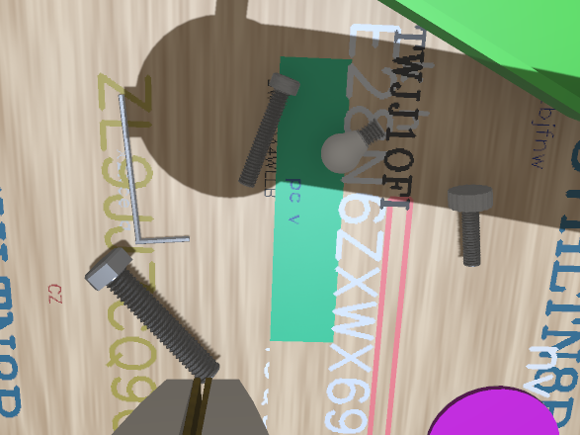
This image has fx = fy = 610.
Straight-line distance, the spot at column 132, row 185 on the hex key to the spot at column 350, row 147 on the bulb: 12.2 cm.
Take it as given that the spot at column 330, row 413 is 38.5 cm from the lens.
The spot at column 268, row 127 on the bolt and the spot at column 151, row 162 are 6.9 cm apart.
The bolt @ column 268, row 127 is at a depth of 32.3 cm.
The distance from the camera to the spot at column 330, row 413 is 38.5 cm.
